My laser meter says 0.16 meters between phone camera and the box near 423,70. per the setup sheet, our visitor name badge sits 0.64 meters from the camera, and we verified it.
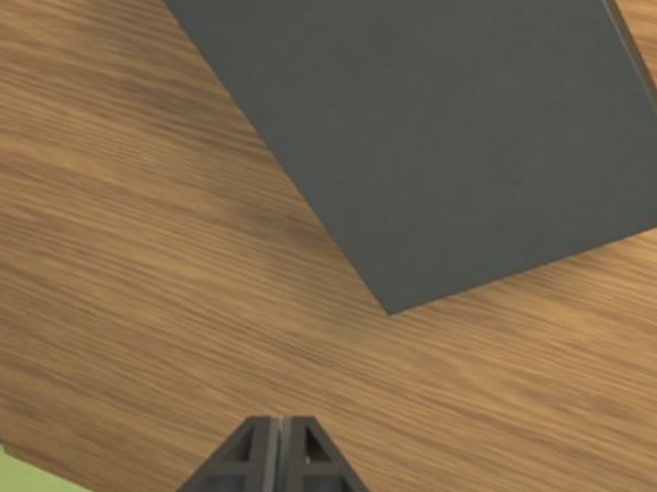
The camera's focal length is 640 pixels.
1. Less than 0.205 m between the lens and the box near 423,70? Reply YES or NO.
YES
